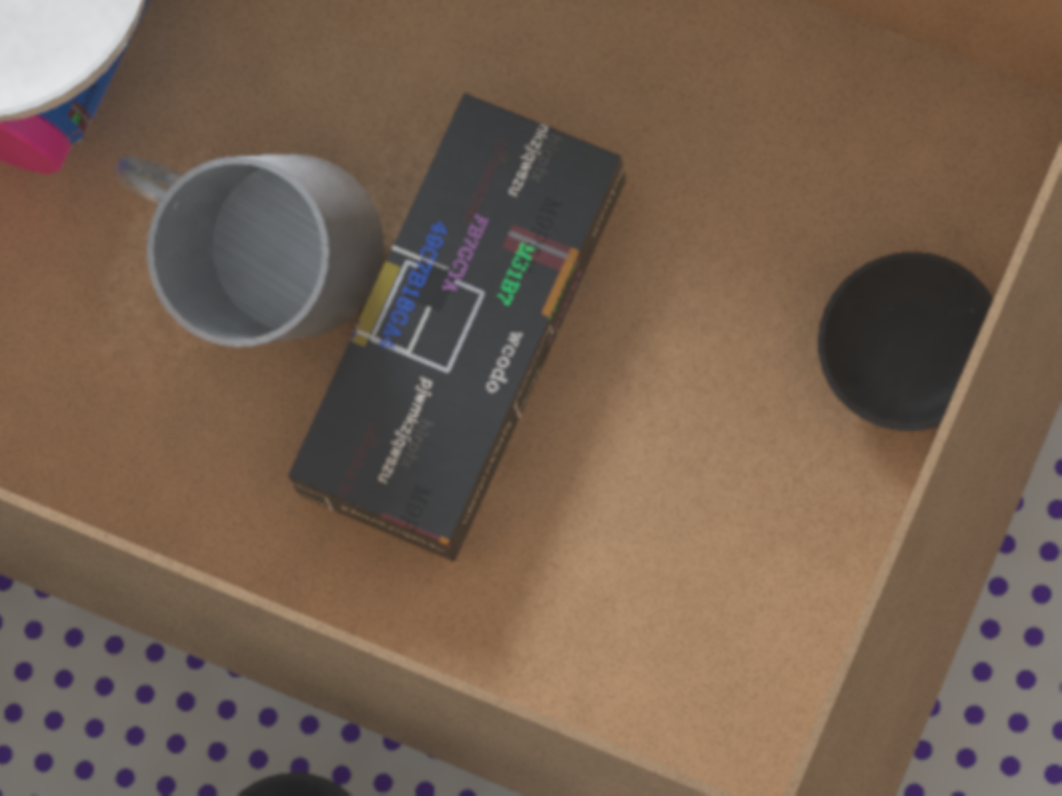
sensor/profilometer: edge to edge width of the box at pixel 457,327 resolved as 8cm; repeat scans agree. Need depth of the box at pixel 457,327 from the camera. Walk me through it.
Physical span ≈ 8.0 cm (as stated)
Edges: (376, 288), (544, 363)
Span in the image = √((544 − 376)² + (363 − 288)²) = 184 px
Focal length ≈ 5580 px
Distance from the camera = focal length × physical span / span in the image = 5580 × 8.0 / 184 = 242.6 cm
